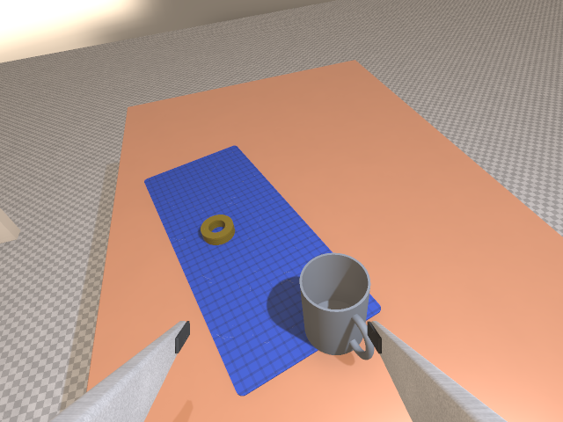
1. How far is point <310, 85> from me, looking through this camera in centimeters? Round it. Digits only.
109
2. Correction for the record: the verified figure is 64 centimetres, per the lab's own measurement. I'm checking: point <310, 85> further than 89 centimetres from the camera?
no
